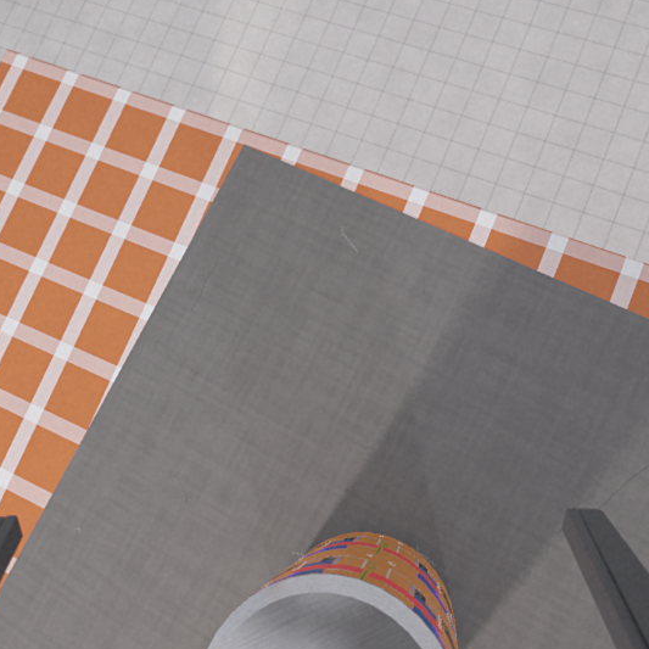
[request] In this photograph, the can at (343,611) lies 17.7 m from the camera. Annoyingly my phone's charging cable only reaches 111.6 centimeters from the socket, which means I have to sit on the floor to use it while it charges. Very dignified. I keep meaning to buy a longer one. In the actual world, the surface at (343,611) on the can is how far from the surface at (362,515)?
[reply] 11.1 centimeters
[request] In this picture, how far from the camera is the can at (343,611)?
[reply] 17.7 m can't be right. It looks like about 17.7 centimeters.
